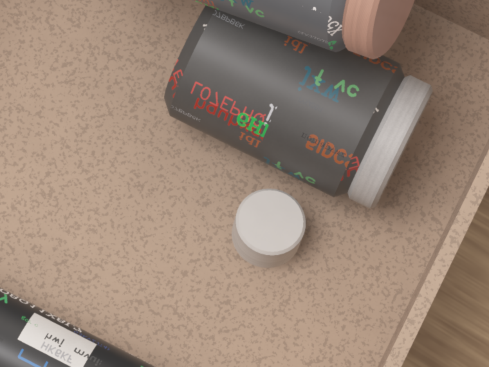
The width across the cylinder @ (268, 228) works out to 3.3cm.
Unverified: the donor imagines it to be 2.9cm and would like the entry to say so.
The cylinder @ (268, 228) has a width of 3.3cm.
